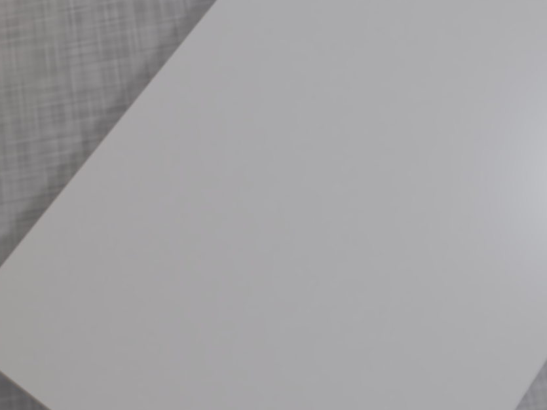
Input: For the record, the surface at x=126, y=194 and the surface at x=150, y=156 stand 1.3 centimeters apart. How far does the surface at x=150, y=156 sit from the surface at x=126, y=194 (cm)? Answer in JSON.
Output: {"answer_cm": 1.3}
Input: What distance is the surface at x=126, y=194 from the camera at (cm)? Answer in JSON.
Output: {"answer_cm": 27.5}
